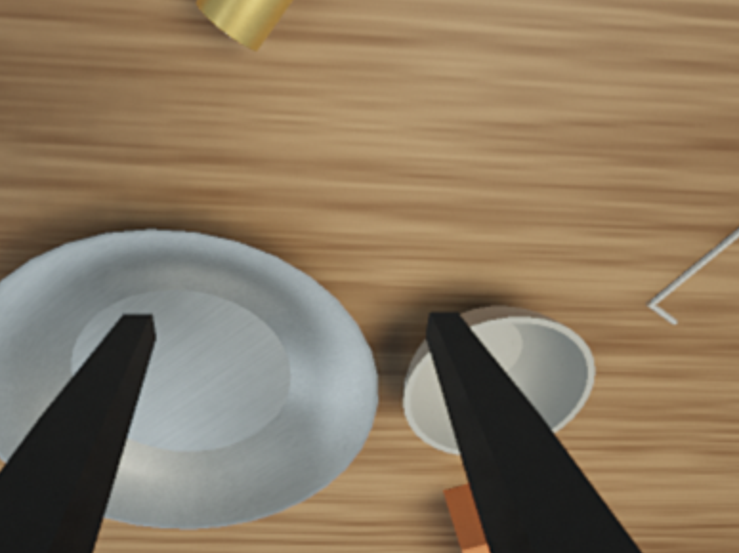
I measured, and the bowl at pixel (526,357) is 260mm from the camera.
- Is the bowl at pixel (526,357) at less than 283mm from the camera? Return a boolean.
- True
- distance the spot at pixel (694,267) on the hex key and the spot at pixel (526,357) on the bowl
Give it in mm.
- Roughly 81mm
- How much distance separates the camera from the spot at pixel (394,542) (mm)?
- Roughly 341mm
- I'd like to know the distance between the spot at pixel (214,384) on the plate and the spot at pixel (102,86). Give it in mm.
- Roughly 142mm
